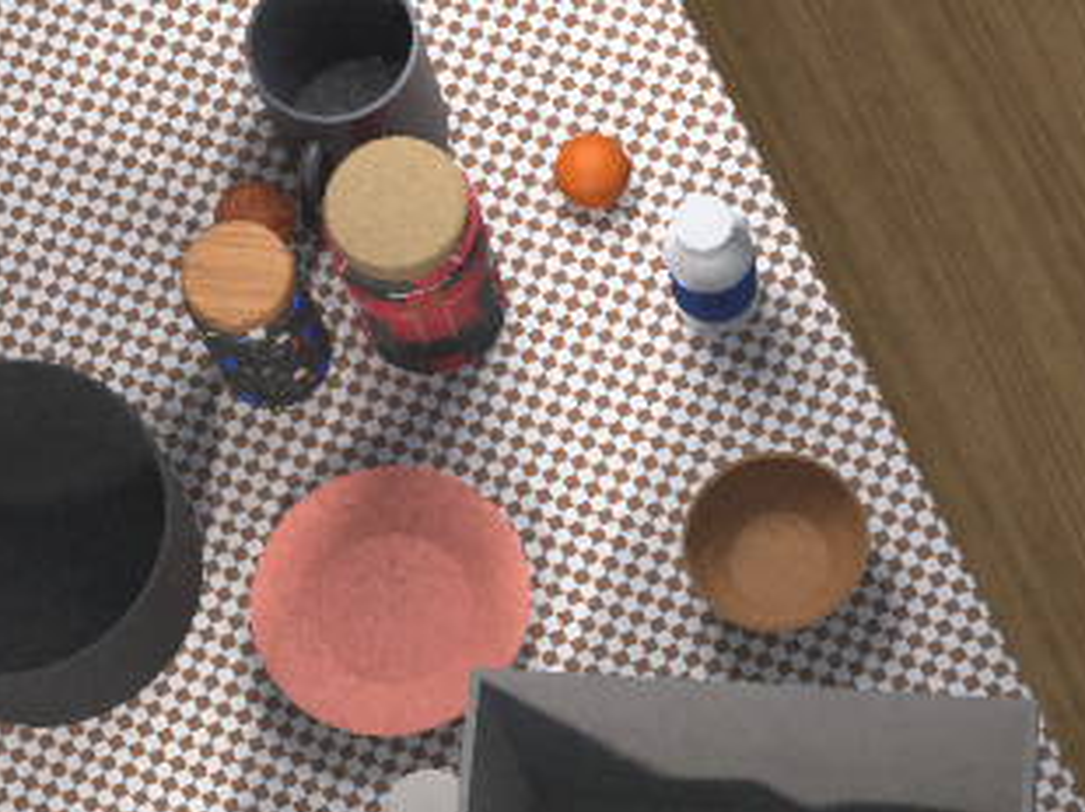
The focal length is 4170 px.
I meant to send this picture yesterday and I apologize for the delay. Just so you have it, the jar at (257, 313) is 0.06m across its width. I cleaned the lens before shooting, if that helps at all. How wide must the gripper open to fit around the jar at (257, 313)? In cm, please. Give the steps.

Real size = 6.0 cm (given)
So the width is 6.0 cm.
